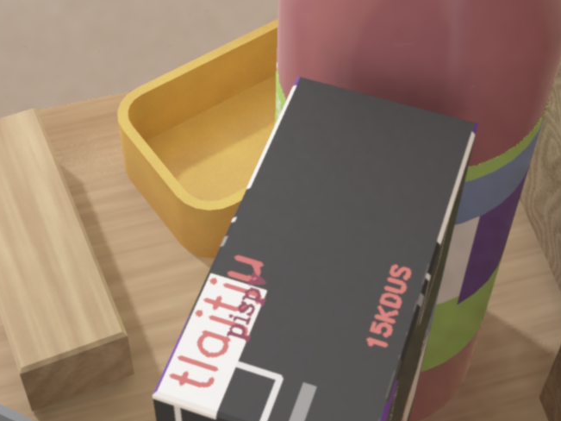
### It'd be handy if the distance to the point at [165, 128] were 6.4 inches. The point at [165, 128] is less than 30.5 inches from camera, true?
Yes

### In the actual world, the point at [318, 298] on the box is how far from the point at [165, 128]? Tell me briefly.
Straight line: 10.9 inches.

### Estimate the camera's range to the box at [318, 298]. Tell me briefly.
About 9 inches from the camera.

